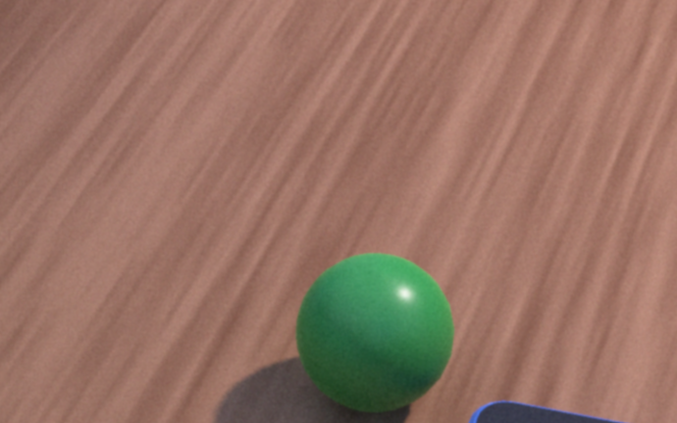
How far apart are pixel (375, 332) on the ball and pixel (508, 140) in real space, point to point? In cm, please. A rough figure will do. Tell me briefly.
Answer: About 14 cm apart.
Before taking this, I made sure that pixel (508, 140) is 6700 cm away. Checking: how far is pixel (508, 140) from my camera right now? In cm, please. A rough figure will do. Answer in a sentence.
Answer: I think there's been a mix-up: it looks like 70 cm, not 6700 cm.
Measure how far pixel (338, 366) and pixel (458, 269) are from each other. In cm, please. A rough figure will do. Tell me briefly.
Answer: Somewhere around 8 cm.
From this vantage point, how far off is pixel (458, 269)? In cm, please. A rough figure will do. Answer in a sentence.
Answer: It's about 65 cm away.
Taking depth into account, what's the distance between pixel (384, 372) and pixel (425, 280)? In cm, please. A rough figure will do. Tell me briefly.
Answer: Just about 3 cm.
